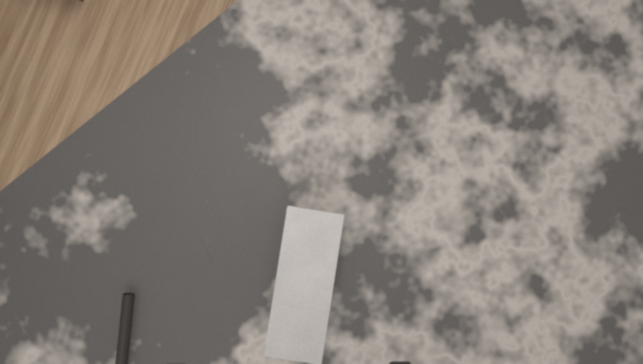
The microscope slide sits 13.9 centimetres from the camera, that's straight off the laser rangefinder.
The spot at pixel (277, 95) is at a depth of 26.1 centimetres.
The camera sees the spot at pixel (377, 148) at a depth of 26 centimetres.
